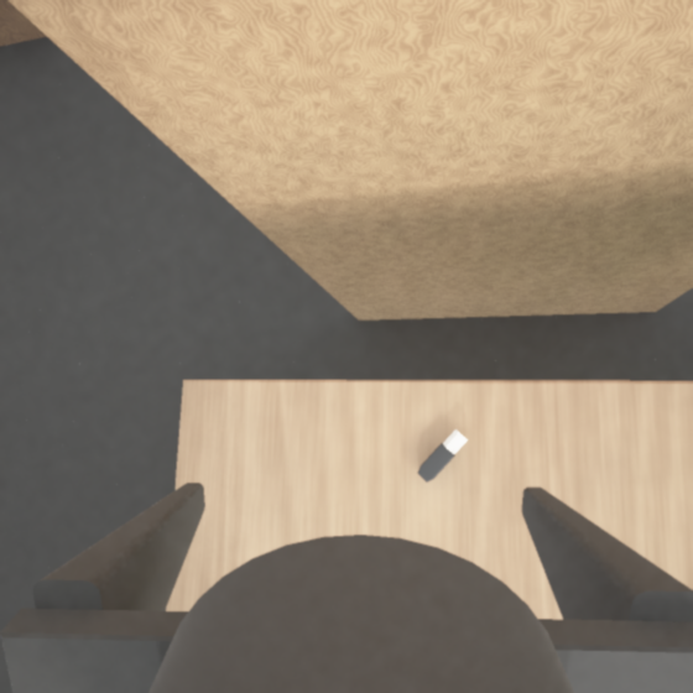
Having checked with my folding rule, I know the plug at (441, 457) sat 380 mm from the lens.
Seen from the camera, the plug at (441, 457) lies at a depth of 380 mm.
